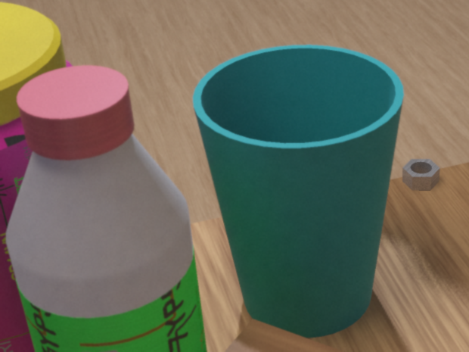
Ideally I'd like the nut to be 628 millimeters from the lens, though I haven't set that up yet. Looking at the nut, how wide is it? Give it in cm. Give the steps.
Depth ≈ 46.7 cm
Endpoints: (402, 174), (439, 174)
Apparent size = 439 − 402 = 37 px
Focal length ≈ 940 px
Real size = depth × apparent size ÷ focal length = 46.7 × 37 ÷ 940 = 1.8 cm
